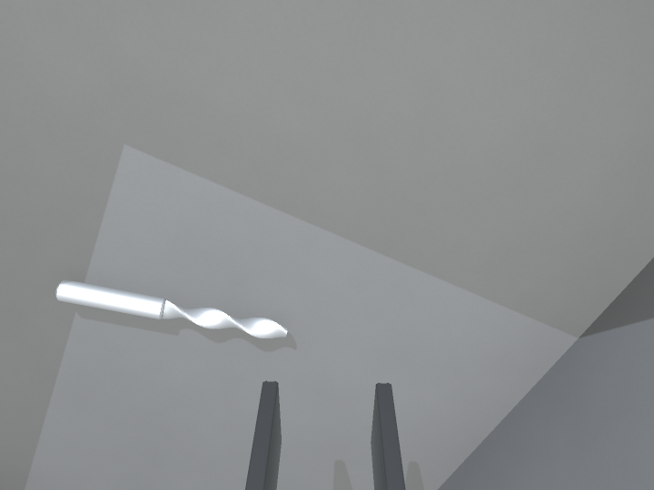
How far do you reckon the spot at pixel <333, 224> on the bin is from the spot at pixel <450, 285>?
4.3 centimetres

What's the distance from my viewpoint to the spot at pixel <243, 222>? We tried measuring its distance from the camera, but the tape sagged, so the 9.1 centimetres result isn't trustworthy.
14.6 centimetres

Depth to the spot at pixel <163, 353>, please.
17 centimetres

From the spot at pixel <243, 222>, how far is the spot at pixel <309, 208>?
2 centimetres

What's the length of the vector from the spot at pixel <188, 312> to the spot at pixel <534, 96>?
11.9 centimetres

